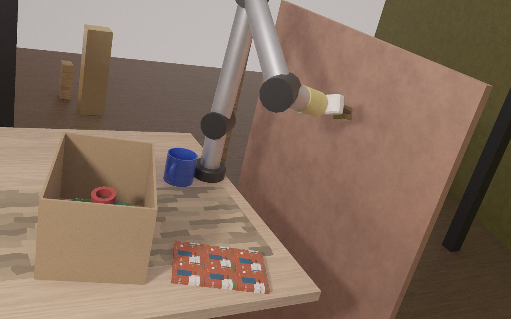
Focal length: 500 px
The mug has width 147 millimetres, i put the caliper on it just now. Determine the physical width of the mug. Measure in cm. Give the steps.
Real size ≈ 14.7 cm (from the question)
No estimate is needed, so the answer is 14.7 cm.
